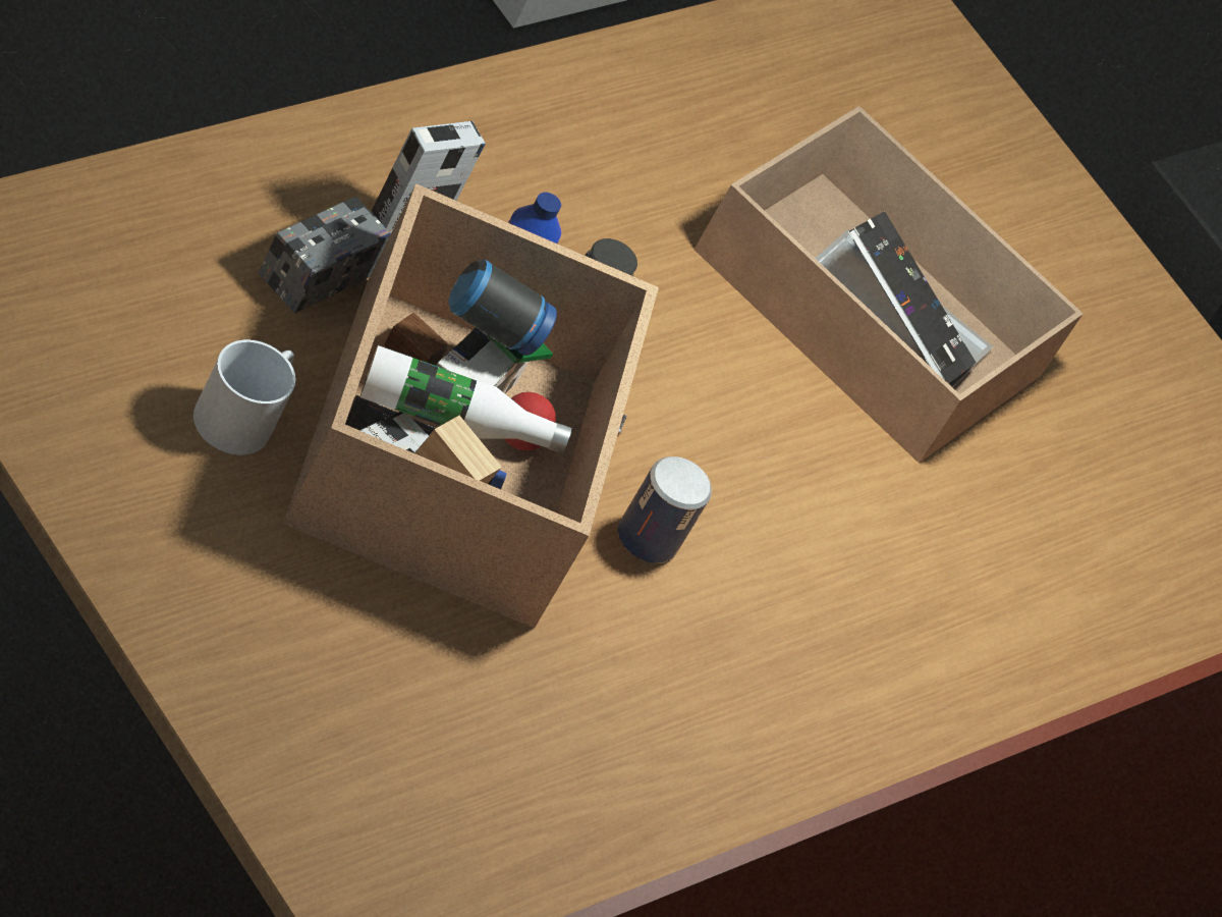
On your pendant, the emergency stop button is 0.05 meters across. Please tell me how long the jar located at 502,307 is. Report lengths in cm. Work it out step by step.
Distance from the camera ≈ 497.0 cm
Edges: (458, 279), (547, 336)
Apparent size = √((547 - 458)² + (336 - 279)²) = 106 px
Focal length ≈ 4460 px
Physical size = distance from the camera × apparent size / focal length = 497.0 × 106 / 4460 = 11.8 cm
